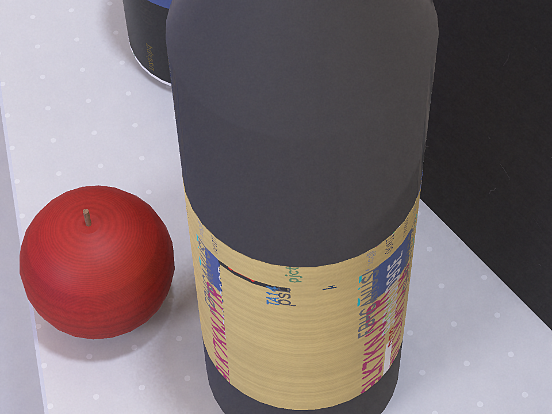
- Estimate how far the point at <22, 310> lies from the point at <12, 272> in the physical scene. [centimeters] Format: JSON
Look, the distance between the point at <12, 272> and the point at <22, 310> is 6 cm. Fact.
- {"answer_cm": 6}
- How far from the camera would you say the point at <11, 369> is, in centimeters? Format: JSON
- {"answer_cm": 181.7}
